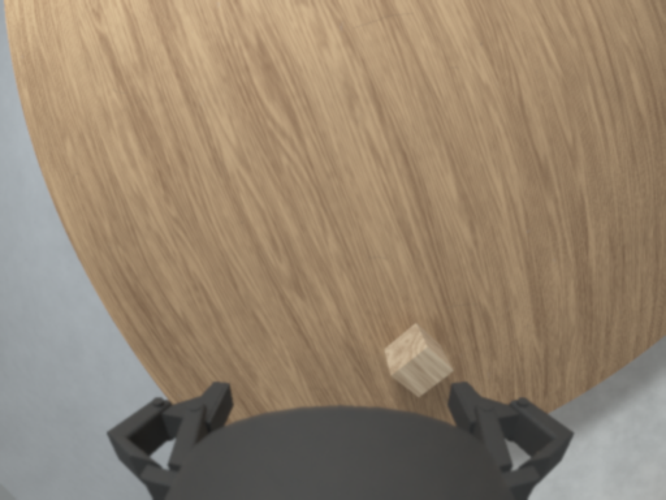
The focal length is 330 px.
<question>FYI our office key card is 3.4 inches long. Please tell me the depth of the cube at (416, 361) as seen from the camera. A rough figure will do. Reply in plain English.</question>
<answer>It's about 9 inches away.</answer>
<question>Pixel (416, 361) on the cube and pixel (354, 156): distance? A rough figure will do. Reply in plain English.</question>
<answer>roughly 6 inches</answer>
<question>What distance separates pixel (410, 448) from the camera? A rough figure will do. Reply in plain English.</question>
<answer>That's 2 inches.</answer>
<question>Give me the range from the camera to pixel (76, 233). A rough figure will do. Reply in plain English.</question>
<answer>10 inches.</answer>
